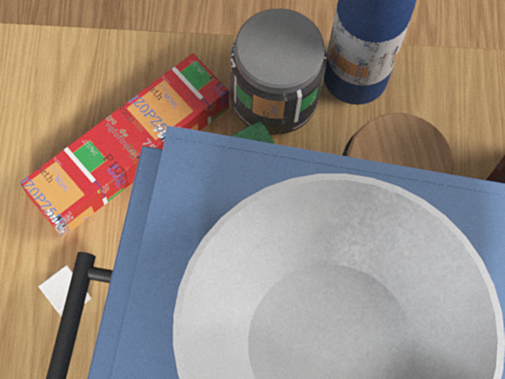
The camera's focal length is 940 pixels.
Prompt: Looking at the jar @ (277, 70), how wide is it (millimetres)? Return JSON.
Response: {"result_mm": 78}

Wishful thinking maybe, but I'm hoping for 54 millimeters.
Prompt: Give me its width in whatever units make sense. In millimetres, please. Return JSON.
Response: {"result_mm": 78}

